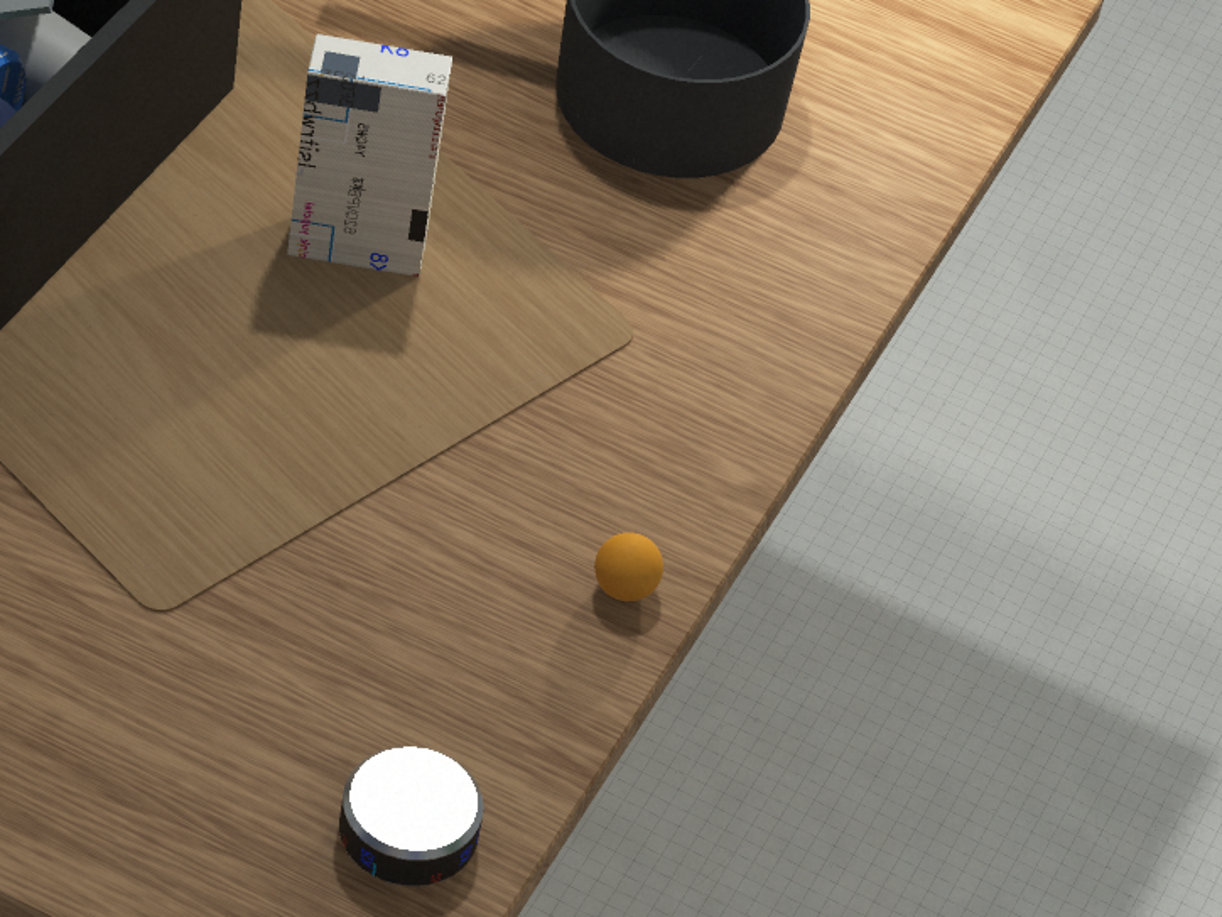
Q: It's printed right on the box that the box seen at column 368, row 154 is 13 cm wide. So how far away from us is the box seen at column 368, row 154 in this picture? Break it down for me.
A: Real size = 13.0 cm, as given
Edges: (298, 145), (435, 165)
Size in the image = √((435 − 298)² + (165 − 145)²) = 138 px
Focal length ≈ 4380 px
Distance from the camera = focal length × real size ÷ size in the image = 4380 × 13.0 ÷ 138 = 412.6 cm
